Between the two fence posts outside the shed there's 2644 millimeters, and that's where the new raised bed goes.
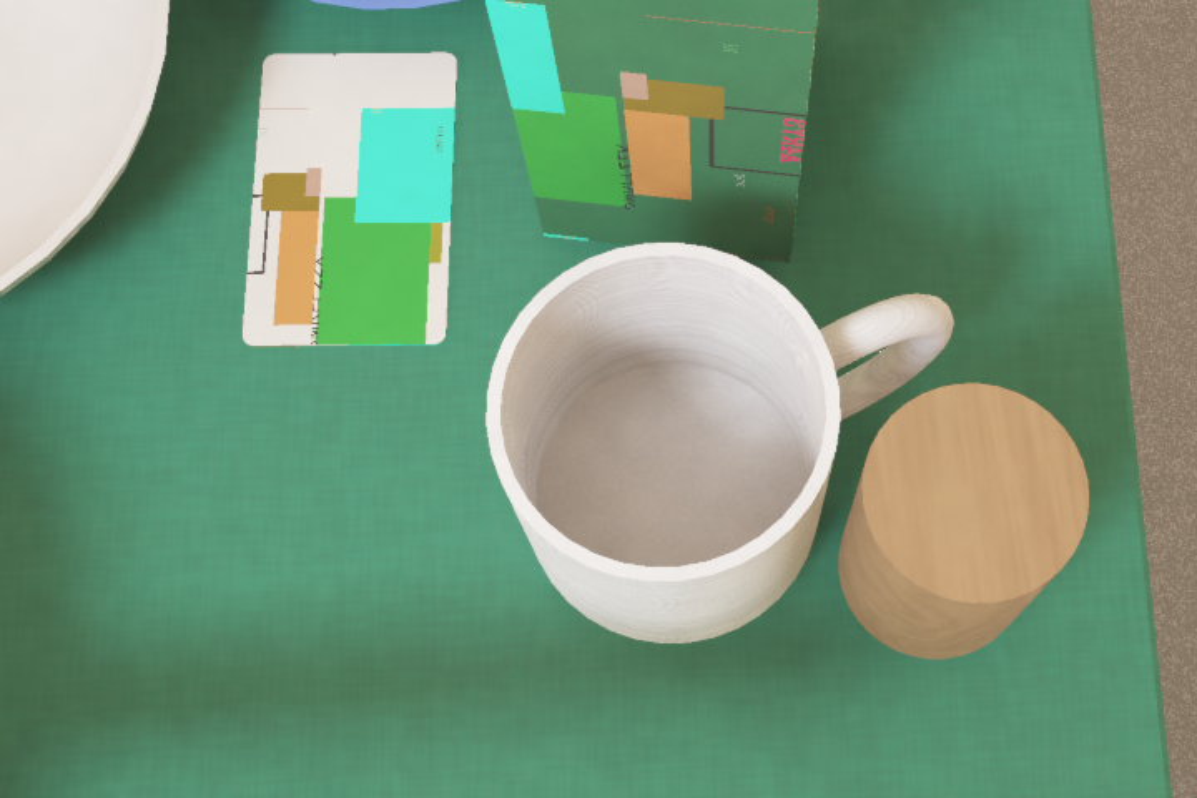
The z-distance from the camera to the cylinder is 367 millimeters.
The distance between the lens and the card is 472 millimeters.
